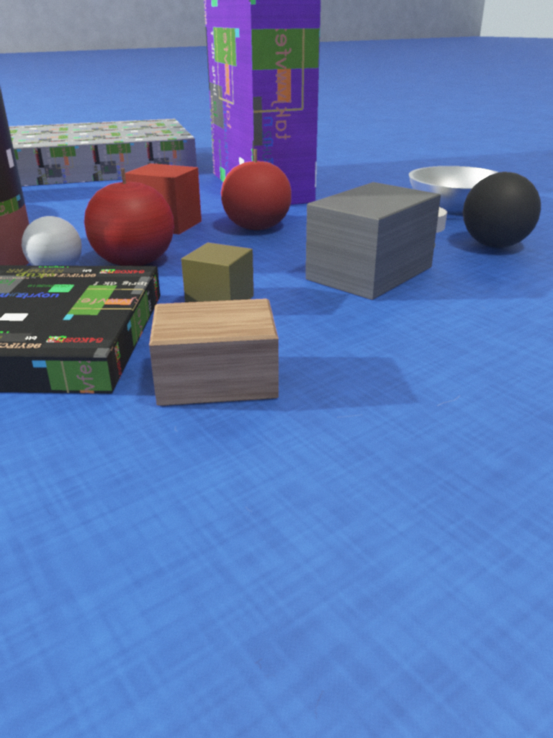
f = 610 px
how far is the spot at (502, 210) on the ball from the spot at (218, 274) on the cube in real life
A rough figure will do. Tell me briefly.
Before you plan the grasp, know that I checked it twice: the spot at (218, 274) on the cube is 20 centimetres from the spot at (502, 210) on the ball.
20 centimetres, as you mentioned.
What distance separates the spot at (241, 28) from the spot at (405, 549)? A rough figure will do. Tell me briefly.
43 centimetres
